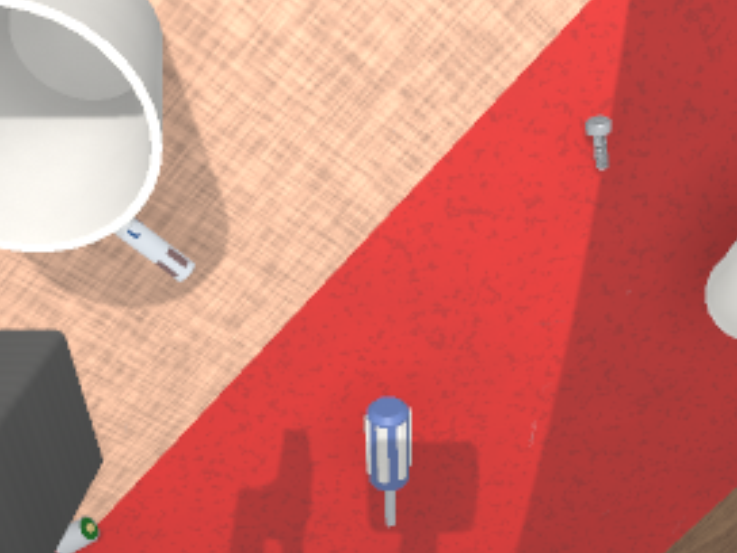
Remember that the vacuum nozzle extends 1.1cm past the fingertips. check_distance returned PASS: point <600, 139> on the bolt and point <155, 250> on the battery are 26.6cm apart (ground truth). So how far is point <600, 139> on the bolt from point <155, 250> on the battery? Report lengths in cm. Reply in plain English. From what you told me, 26.6 cm.
